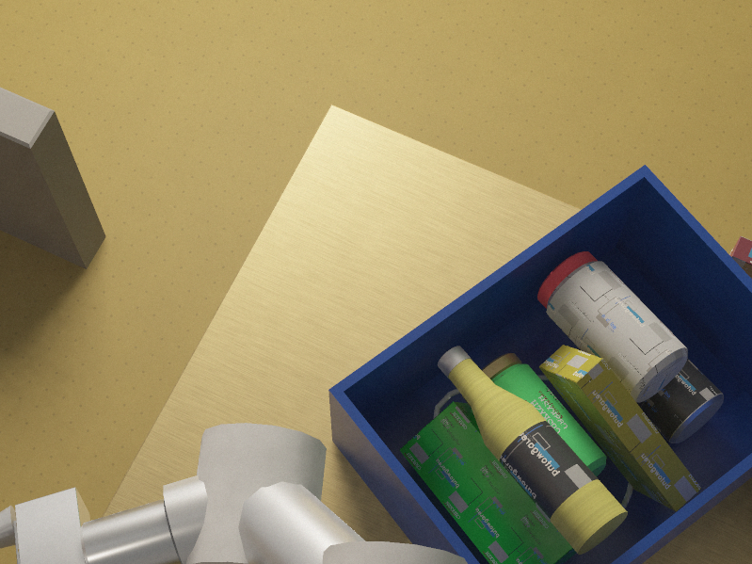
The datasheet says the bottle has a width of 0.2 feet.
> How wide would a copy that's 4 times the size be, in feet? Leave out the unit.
0.8
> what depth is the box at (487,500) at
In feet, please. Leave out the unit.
4.7
